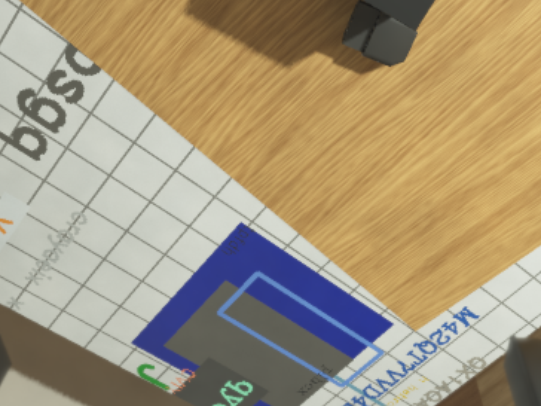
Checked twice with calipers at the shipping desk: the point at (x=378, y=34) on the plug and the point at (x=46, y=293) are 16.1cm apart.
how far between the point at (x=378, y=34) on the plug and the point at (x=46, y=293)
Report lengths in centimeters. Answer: I get 16.1cm.
